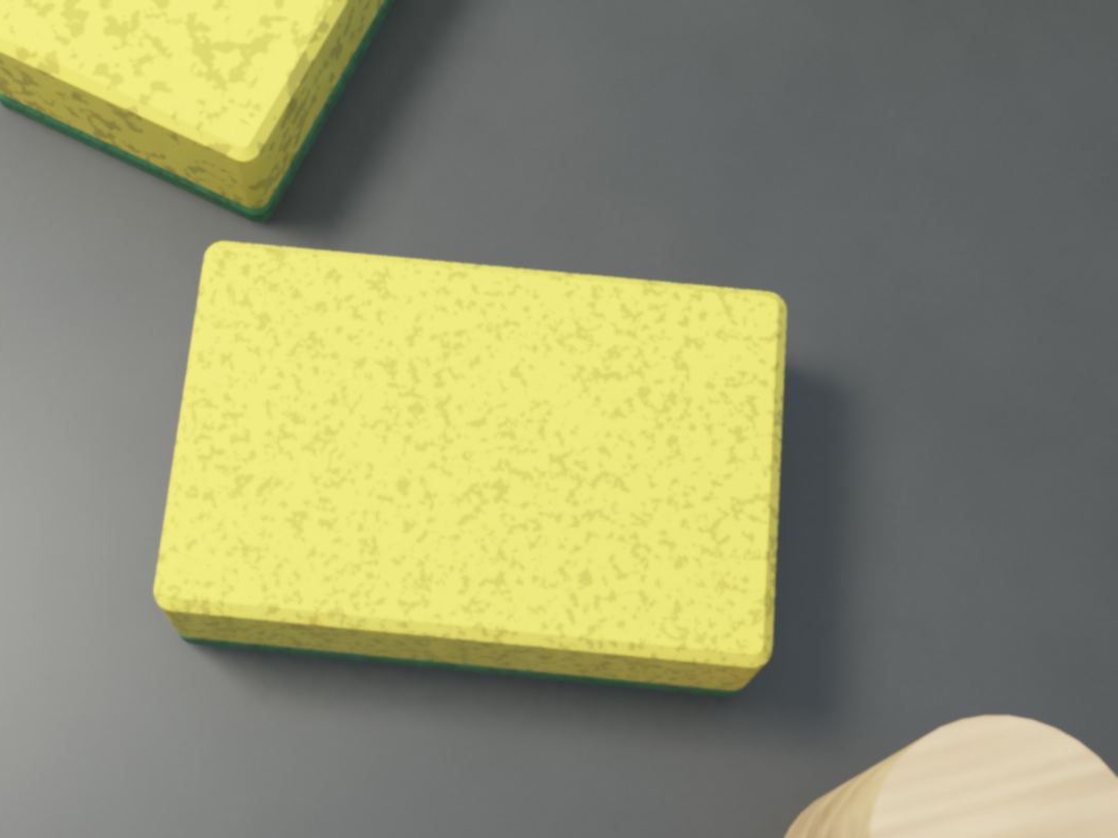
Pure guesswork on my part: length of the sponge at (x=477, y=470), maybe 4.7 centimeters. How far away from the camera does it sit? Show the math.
True size: about 11.0 cm
Opposite edges: (178, 440), (777, 497)
Size in the image = sqrt((777 - 178)^2 + (497 - 440)^2) = 602 px
Focal length: about 1830 px
Distance = focal length * true size / size in the image = 1830 * 11.0 / 602 = 33.4 cm
